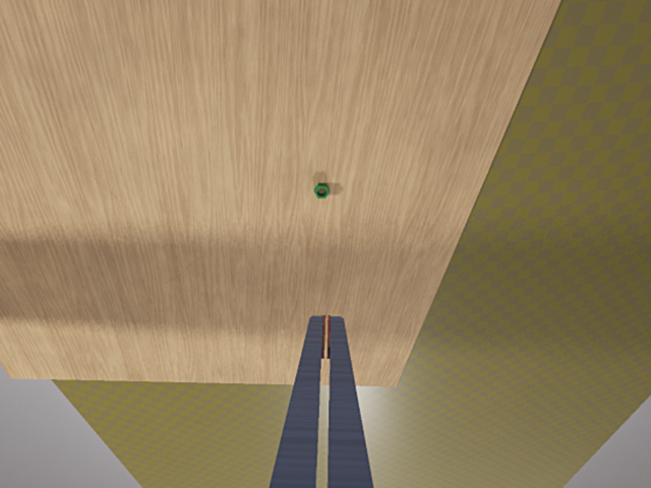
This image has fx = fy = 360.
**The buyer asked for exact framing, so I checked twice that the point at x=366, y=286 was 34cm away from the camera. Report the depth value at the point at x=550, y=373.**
about 44.9cm

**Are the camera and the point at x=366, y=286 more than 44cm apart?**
no

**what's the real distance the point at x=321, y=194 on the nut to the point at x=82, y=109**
about 16.6cm

